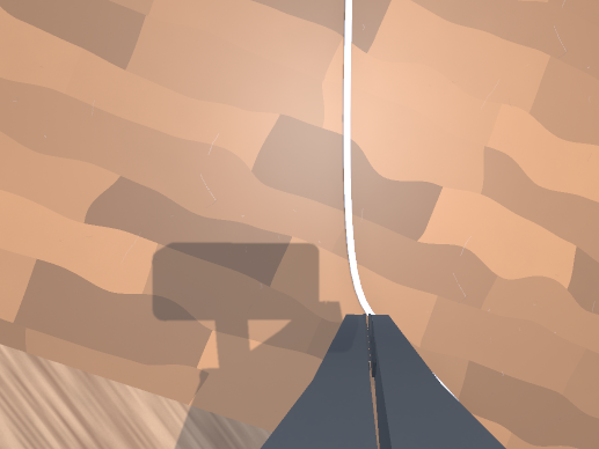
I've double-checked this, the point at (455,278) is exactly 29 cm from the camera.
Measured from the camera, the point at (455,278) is 29 cm away.
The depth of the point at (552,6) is 27 cm.
